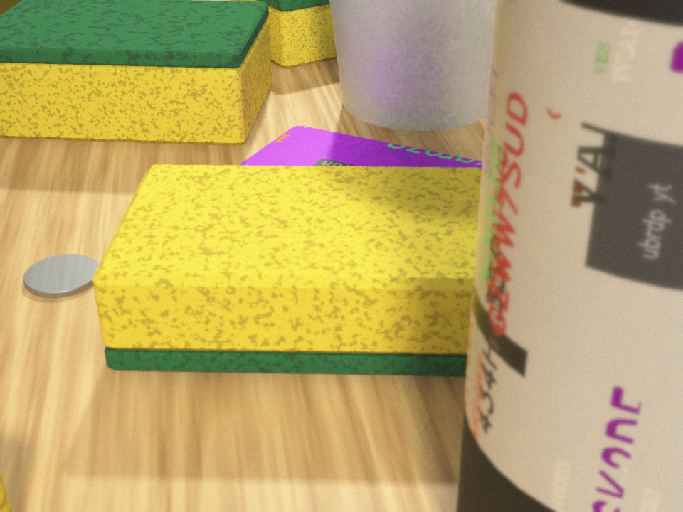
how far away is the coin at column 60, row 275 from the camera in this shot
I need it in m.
0.274
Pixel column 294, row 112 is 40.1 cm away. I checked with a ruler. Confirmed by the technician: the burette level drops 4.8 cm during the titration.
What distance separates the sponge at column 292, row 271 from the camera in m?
0.232
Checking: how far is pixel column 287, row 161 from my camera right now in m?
0.355
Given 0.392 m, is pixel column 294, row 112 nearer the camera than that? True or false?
false
